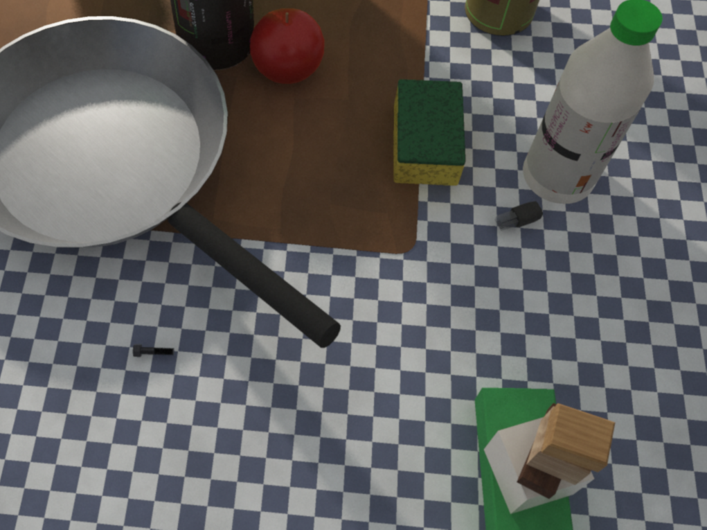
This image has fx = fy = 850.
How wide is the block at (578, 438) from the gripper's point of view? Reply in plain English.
Just about 36mm.
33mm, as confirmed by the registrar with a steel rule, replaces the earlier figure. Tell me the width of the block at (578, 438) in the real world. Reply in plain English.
33mm wide.
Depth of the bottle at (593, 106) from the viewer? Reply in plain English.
561mm from the camera.
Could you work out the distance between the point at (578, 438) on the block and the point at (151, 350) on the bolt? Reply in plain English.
I get 295mm.
